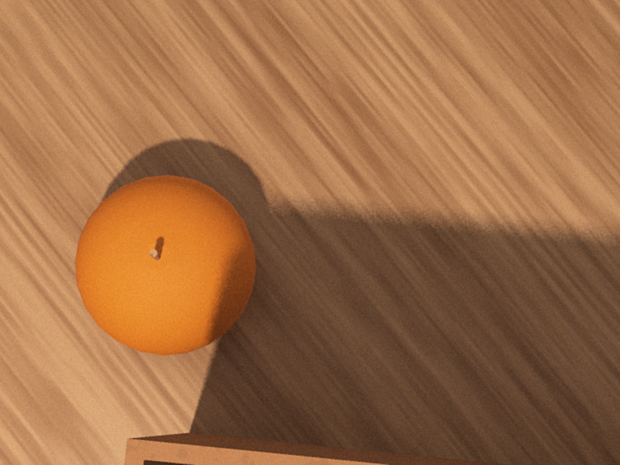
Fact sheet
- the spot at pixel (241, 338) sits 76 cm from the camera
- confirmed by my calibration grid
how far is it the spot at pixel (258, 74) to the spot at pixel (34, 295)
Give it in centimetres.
approximately 15.8 cm
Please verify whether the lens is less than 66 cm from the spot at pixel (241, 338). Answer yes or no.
no
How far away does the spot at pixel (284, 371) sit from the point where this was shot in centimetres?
approximately 75.8 cm
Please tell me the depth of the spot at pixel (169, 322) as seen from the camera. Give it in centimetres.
approximately 69.3 cm
